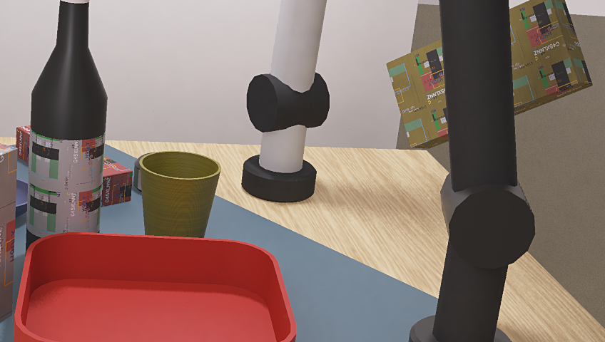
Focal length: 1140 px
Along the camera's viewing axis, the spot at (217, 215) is 139.4 centimetres out.
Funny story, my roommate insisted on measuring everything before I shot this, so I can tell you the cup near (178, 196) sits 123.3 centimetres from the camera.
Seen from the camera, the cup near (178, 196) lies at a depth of 123.3 centimetres.
